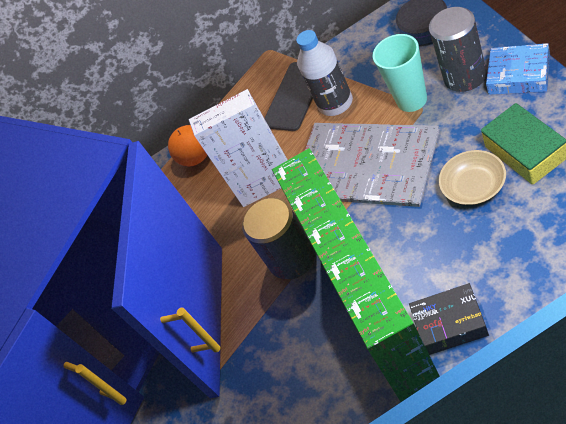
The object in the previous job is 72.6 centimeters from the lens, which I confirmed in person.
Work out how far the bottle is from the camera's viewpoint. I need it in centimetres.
126.7
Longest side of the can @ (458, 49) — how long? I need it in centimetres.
13.1
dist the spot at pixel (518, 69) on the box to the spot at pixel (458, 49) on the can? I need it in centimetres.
10.4
